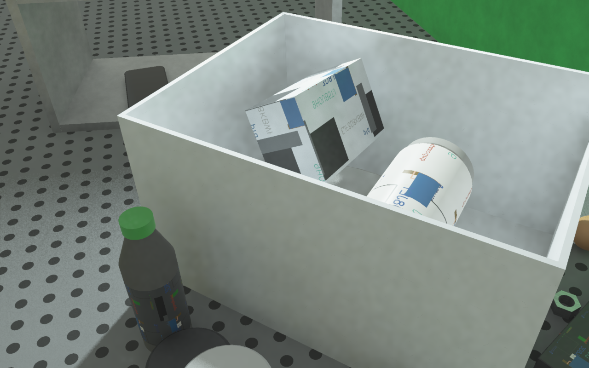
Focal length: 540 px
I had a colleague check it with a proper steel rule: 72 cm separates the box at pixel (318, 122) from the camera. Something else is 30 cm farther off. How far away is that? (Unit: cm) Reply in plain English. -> That would be 102 cm.
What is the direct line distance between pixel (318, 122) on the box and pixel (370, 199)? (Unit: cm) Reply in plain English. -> It comes to 22 cm.
